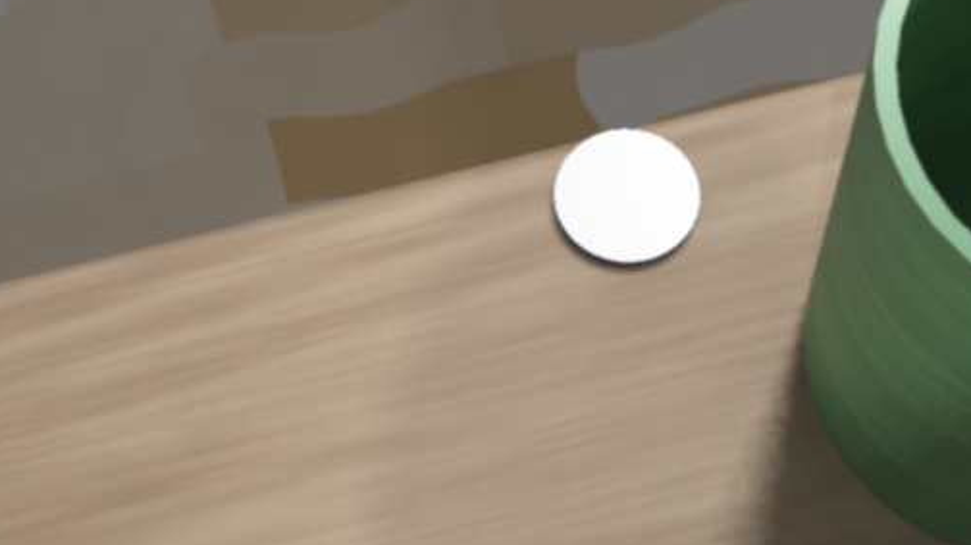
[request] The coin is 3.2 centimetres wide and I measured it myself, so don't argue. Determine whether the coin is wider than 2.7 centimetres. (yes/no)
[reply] yes
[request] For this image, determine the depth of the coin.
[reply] about 68.7 centimetres
